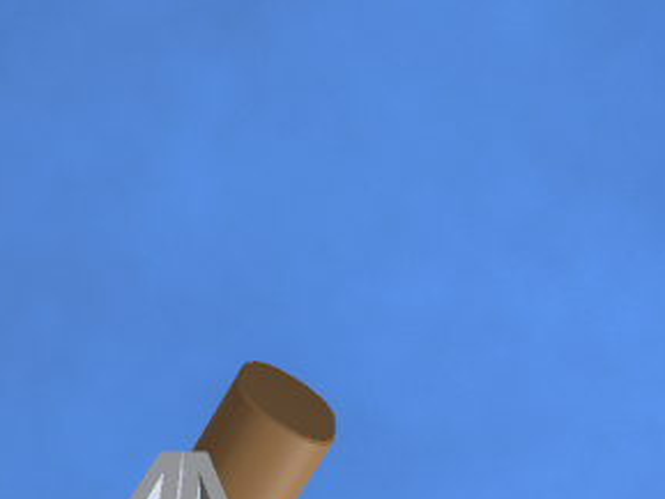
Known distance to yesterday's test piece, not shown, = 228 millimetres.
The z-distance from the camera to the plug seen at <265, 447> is 140 millimetres.
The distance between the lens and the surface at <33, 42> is 165 millimetres.
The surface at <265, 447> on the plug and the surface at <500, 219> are 83 millimetres apart.
